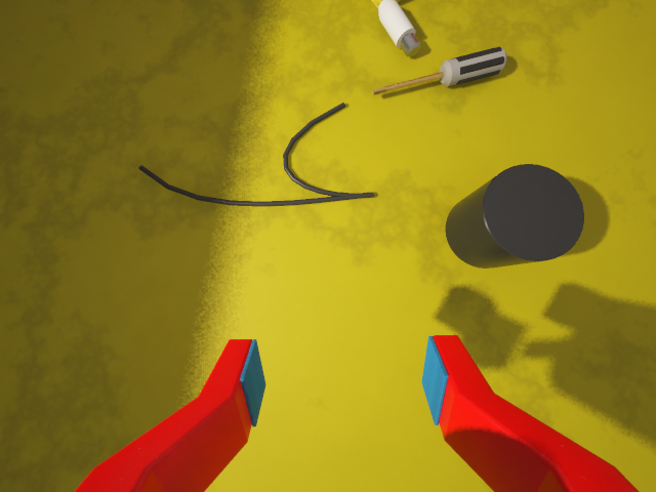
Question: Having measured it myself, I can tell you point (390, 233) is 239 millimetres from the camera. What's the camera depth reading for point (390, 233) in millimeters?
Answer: 239 millimetres

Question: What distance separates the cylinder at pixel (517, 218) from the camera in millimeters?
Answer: 176 millimetres

